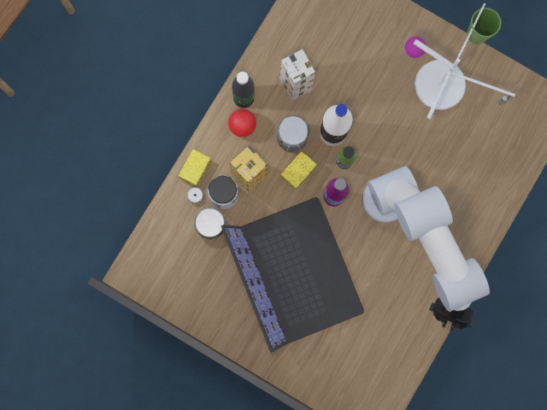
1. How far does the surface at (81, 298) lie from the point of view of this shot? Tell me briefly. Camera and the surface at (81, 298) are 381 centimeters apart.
The depth is 381 centimeters.
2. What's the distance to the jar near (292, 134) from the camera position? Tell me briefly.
That's 287 centimeters.
